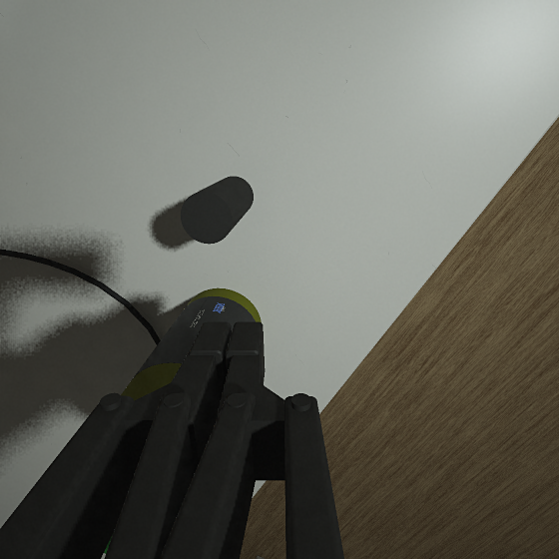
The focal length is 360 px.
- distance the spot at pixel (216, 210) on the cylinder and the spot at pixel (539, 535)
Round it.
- 178 centimetres.
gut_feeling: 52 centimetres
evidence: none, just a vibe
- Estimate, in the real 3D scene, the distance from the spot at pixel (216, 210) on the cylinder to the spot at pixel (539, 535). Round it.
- 178 centimetres.
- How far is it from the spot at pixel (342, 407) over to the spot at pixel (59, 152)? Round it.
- 112 centimetres.
